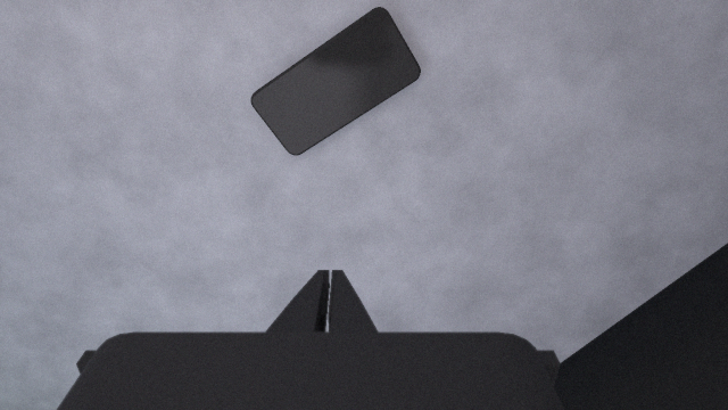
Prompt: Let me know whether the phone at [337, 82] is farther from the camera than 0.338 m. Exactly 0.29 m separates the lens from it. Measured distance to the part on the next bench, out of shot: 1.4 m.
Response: No

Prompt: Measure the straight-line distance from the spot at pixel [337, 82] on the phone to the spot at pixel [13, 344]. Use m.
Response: 0.368

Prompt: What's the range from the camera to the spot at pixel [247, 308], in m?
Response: 0.381

